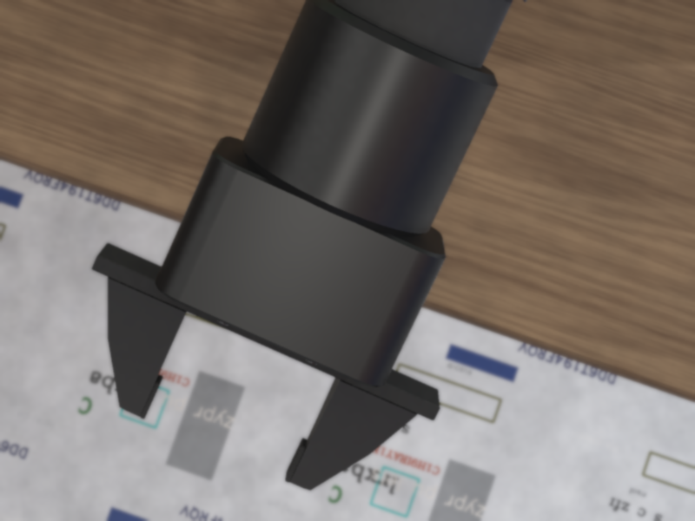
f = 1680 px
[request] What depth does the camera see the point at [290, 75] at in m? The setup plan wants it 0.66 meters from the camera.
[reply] 0.57
